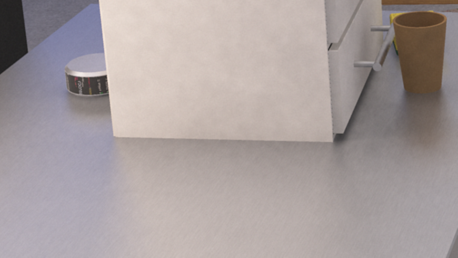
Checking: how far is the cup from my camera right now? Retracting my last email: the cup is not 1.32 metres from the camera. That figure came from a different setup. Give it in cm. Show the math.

Physical span ≈ 10.7 cm
Endpoints: (419, 11), (419, 93)
Apparent span = 93 - 11 = 82 px
Focal length ≈ 1520 px
Distance = focal length * physical span / apparent span = 1520 * 10.7 / 82 = 198.3 cm
